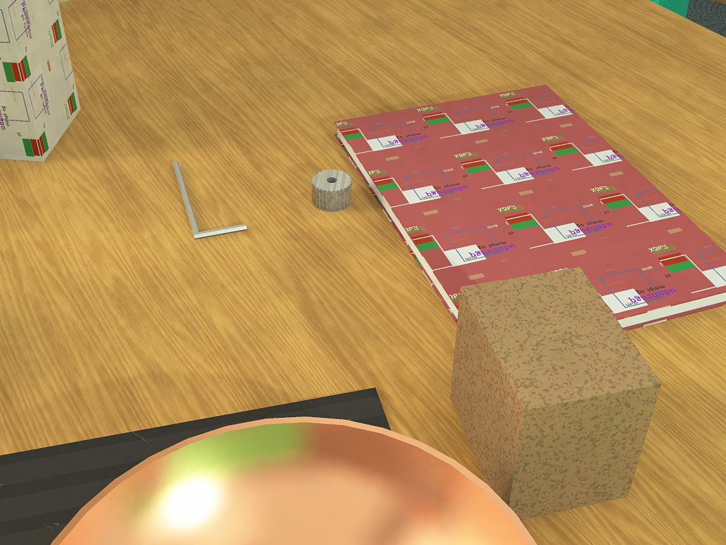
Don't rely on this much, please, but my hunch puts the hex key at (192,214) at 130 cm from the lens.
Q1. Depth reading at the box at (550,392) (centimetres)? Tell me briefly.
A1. Around 35.4 cm.

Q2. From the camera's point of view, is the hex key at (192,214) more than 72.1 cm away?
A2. no

